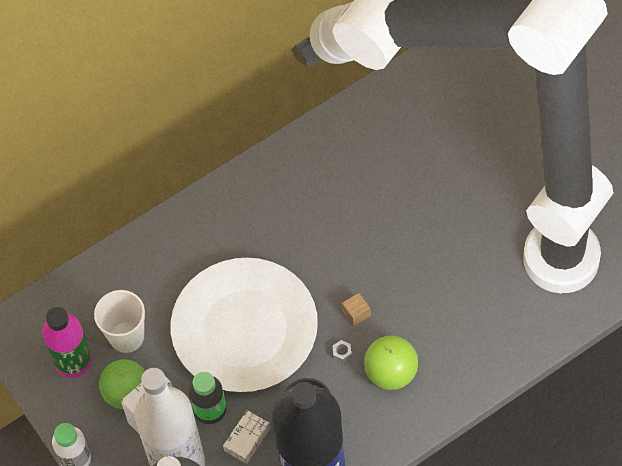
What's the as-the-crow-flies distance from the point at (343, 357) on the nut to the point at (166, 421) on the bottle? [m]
0.35 m
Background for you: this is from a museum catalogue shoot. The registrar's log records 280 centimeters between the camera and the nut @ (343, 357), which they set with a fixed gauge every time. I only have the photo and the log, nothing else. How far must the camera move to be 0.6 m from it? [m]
2.2 m
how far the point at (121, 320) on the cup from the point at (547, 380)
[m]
1.01 m
